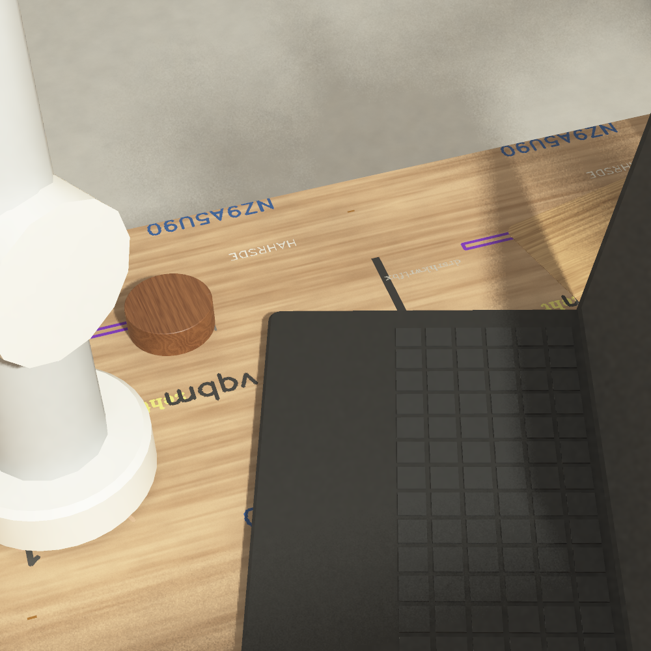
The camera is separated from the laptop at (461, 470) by 31.5 inches.
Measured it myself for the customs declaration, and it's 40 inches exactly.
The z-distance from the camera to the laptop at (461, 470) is 40 inches.
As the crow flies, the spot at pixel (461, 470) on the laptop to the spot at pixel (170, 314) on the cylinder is 10.9 inches.
